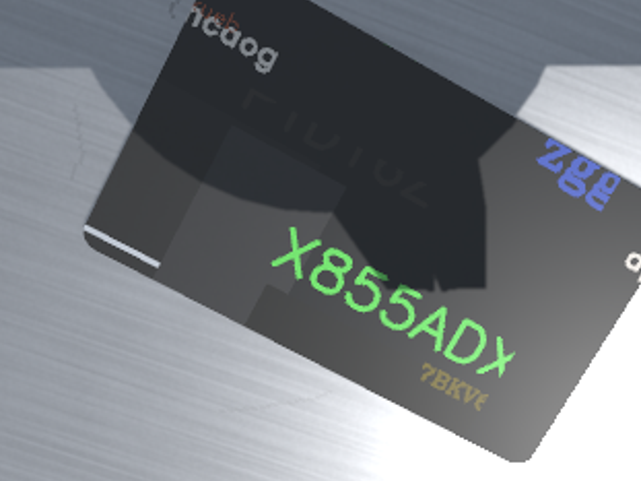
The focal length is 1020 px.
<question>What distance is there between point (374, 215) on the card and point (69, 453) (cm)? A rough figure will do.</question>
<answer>Approx. 7 cm</answer>
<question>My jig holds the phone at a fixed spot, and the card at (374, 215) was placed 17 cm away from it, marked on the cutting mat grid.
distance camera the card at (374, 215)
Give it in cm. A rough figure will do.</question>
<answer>17 cm</answer>
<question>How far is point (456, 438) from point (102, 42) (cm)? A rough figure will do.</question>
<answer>Approx. 9 cm</answer>
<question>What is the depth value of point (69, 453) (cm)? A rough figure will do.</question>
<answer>Approx. 19 cm</answer>
